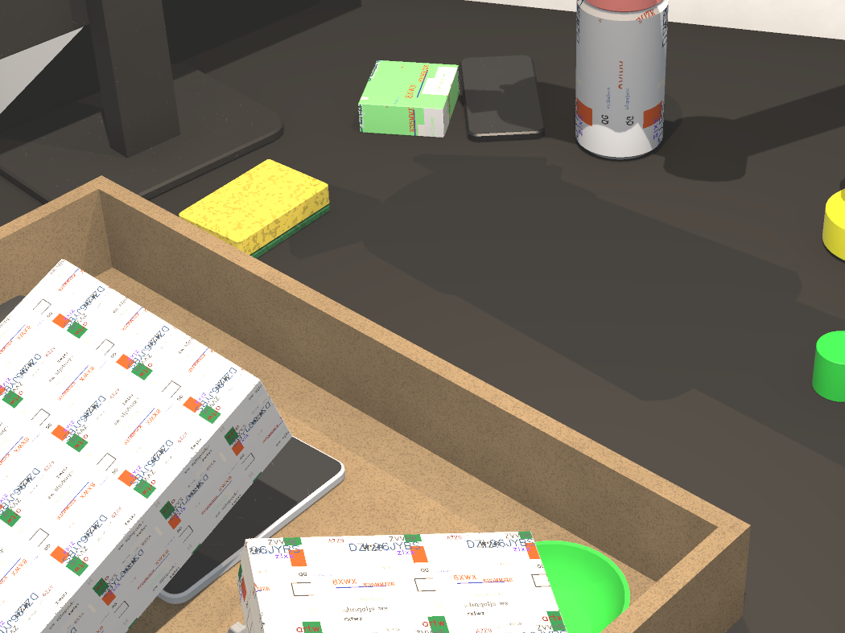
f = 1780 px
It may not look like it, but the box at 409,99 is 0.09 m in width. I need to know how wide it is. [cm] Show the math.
Actual size: about 9.0 cm (from the question)
No estimate is needed, so the answer is 9.0 cm.
